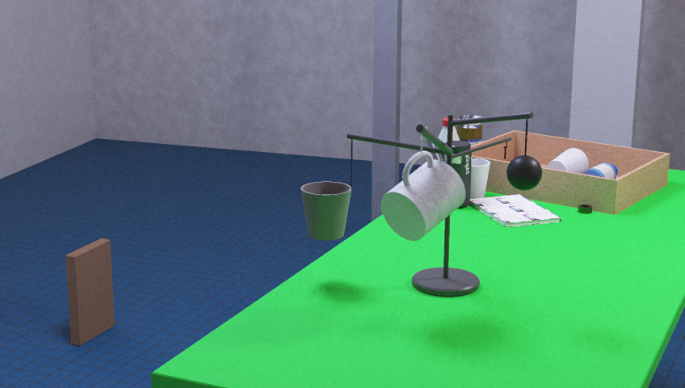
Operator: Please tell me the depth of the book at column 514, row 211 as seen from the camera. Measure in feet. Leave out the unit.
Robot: 7.9
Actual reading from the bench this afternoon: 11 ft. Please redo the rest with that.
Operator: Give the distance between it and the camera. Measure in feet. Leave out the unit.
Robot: 11
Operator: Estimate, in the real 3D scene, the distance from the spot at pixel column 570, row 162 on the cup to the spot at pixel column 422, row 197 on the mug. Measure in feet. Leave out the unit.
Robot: 4.2
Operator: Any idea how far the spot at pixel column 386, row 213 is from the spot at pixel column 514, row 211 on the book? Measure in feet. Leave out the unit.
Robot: 2.9
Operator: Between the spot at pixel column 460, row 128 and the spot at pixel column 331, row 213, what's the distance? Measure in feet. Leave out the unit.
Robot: 3.9
